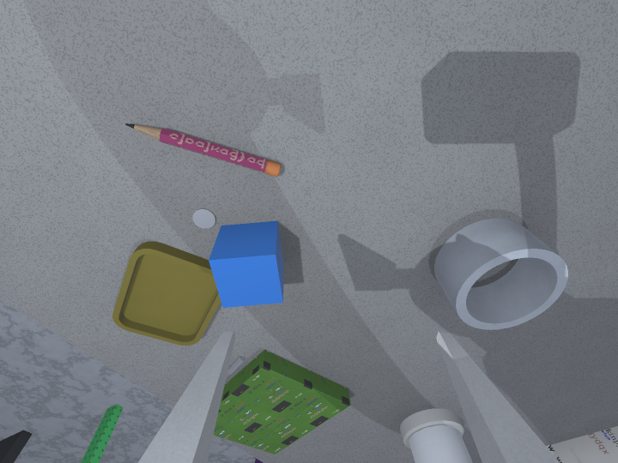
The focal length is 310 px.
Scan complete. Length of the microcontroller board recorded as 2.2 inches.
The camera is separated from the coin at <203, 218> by 10.4 inches.
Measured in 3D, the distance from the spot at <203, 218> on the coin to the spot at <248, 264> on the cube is 2.6 inches.
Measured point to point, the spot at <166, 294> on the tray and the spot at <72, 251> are 3.5 inches apart.
